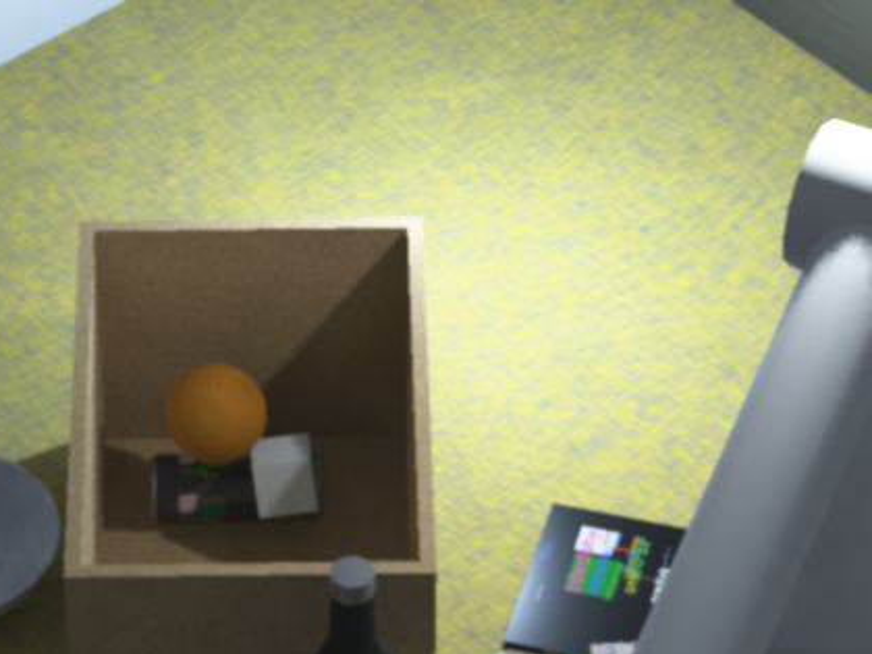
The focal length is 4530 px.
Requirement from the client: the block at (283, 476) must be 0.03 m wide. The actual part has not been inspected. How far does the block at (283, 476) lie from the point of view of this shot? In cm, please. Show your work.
True size ≈ 4.4 cm
Opposite edges: (254, 479), (311, 471)
Size in the image = sqrt((311 - 254)^2 + (479 - 471)^2) = 58 px
Distance from the camera = focal length * true size / size in the image = 4530 * 4.4 / 58 = 343.7 cm
